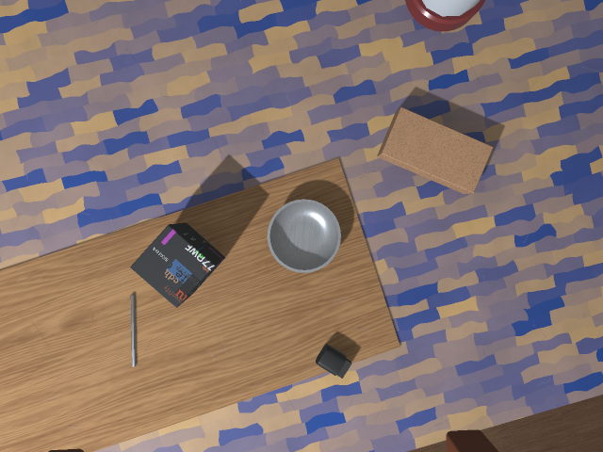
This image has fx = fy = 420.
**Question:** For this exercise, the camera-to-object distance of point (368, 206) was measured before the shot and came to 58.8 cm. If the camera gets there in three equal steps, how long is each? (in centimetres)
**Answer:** 19.6

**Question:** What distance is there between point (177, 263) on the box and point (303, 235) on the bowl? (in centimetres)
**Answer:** 17.3

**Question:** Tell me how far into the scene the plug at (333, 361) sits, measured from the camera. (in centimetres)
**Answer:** 56.7

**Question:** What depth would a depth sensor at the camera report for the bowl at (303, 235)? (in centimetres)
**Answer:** 57.9

